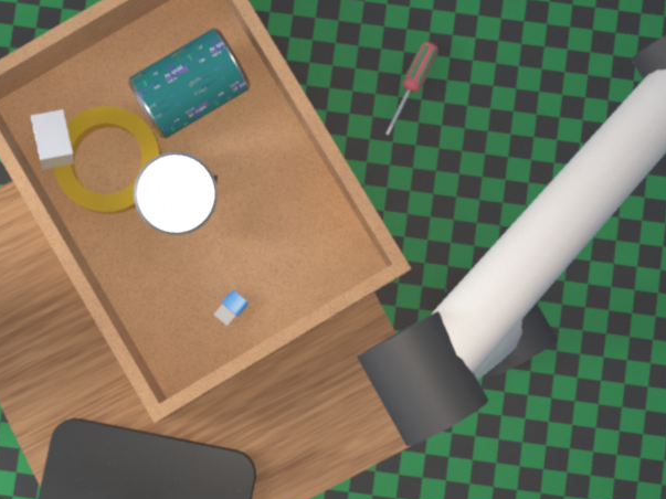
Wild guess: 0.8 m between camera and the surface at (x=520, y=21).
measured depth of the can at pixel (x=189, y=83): 1.2 m.
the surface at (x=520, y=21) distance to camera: 1.3 m.
